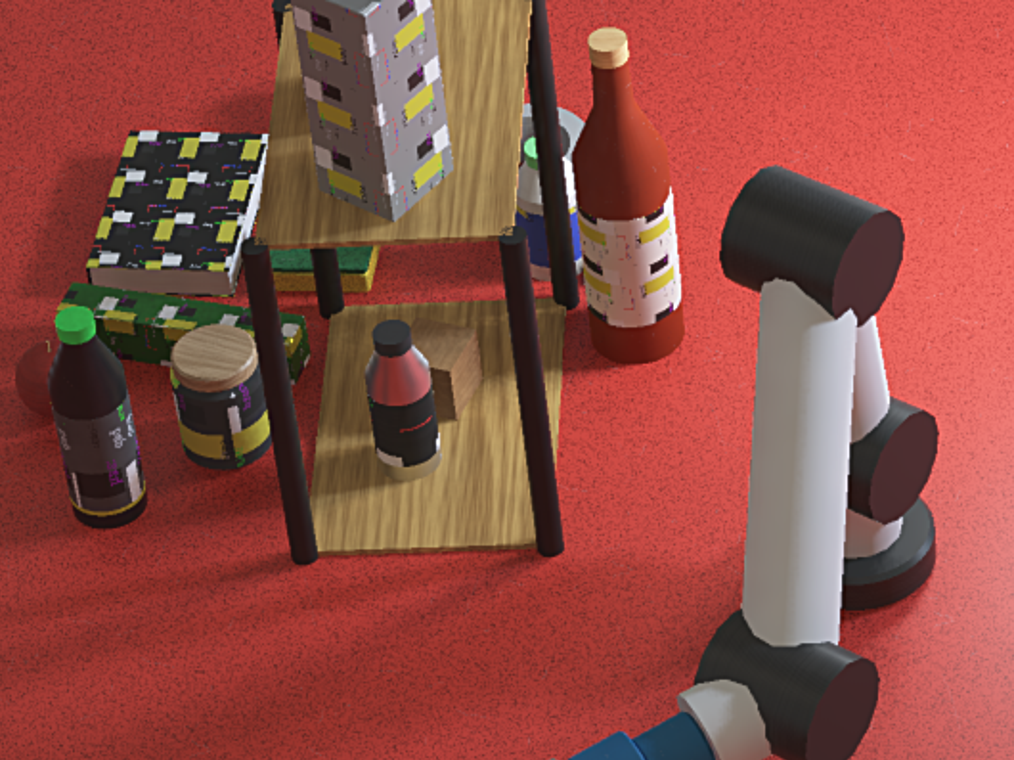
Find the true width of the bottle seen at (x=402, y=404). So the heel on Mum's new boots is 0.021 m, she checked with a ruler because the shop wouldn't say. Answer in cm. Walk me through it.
Depth: about 427.1 cm
Edges: (370, 404), (433, 395)
Size in pixels = sqrt((433 - 370)^2 + (404 - 395)^2) = 64 px
Focal length: about 5490 px
Physical size = depth * size in pixels / focal length = 427.1 * 64 / 5490 = 5.0 cm
